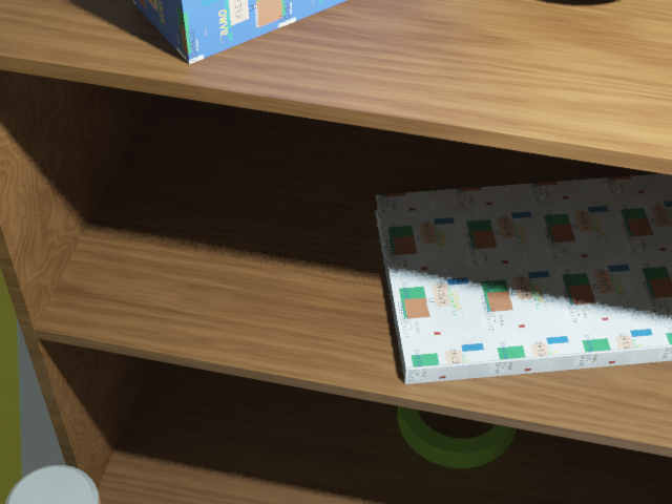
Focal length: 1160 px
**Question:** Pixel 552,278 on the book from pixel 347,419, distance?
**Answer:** 291 mm

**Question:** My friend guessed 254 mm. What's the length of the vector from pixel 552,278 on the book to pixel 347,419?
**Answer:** 291 mm

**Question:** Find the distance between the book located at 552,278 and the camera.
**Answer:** 779 mm

